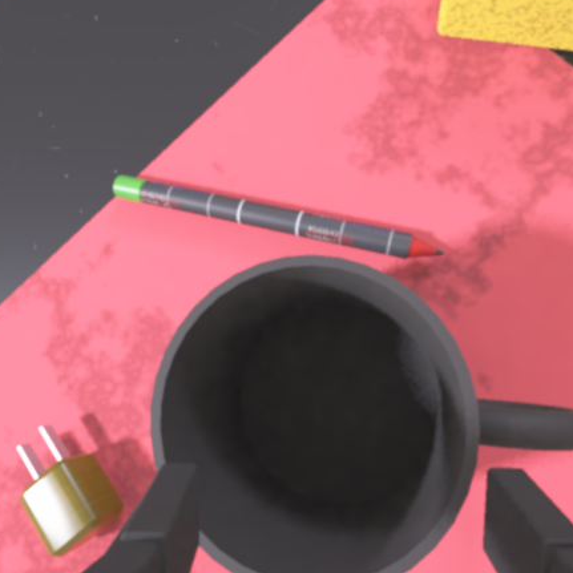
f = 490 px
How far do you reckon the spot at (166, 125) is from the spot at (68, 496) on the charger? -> 168 millimetres
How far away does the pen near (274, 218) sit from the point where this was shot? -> 205 millimetres
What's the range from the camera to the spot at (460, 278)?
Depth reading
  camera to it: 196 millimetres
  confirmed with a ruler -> 196 millimetres
